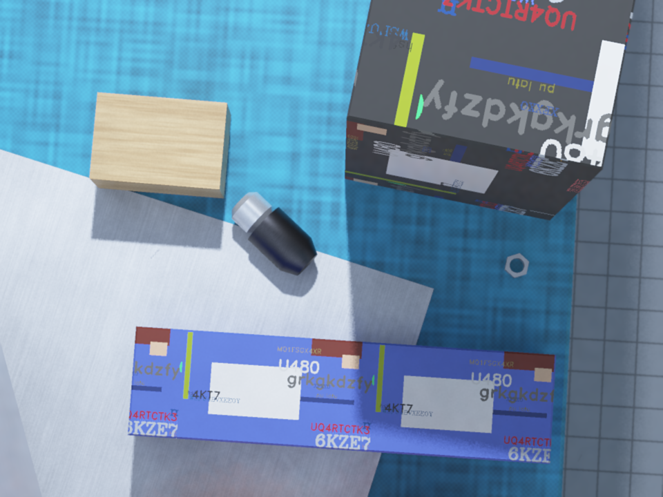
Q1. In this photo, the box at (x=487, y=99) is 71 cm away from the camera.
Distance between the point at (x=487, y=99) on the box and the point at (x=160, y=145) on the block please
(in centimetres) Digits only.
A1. 19.2

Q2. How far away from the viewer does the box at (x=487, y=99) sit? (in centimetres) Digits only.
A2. 71

